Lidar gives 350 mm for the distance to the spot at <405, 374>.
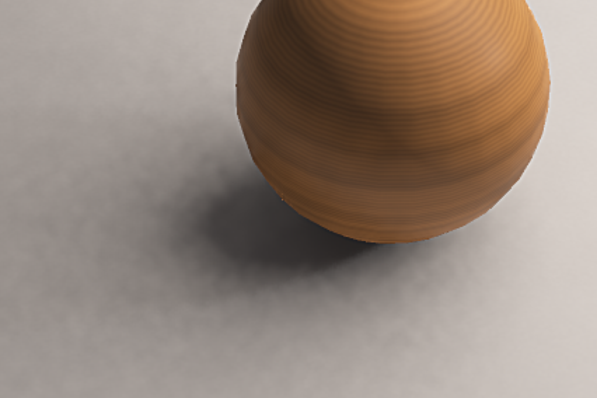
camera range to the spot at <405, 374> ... 350 mm
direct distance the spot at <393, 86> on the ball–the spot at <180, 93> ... 65 mm
